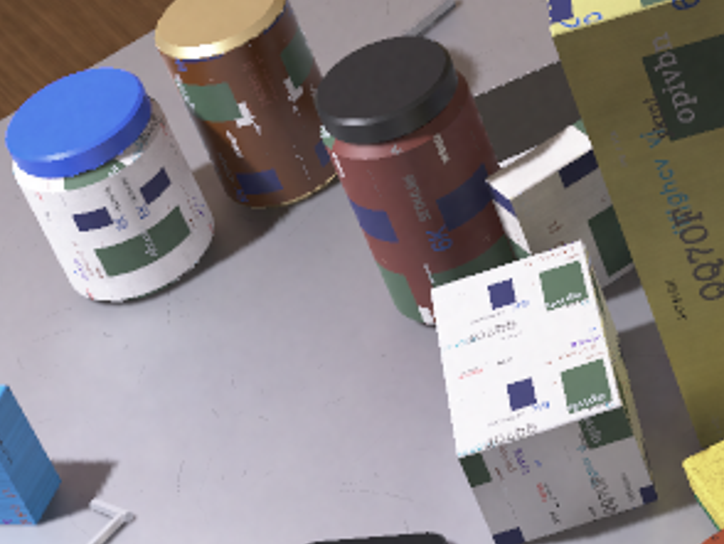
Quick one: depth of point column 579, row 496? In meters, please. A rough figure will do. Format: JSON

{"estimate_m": 1.3}

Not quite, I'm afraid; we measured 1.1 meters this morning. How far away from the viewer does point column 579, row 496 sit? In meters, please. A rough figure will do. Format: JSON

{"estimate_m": 1.1}

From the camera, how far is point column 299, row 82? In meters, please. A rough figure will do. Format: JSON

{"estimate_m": 1.3}

